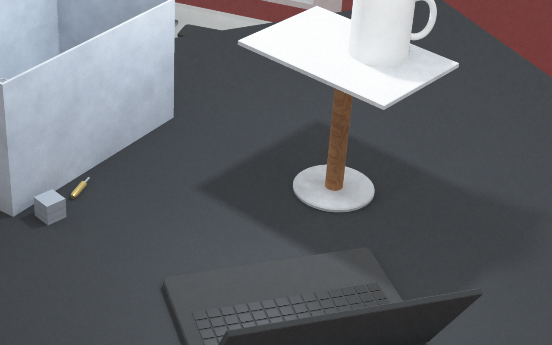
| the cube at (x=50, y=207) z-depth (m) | 1.62 |
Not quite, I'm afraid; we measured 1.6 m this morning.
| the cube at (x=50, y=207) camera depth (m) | 1.6 |
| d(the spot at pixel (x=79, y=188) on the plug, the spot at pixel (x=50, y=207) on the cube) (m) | 0.09 |
